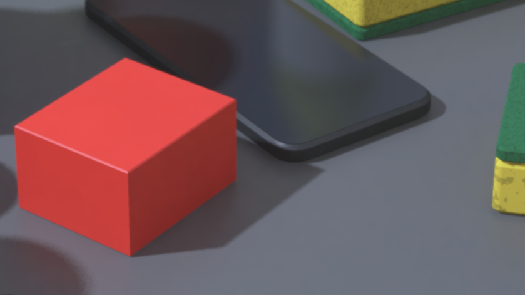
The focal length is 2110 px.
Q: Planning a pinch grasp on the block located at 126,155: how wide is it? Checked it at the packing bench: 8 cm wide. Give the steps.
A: True span ≈ 8.0 cm, as given
So the width is 8.0 cm.
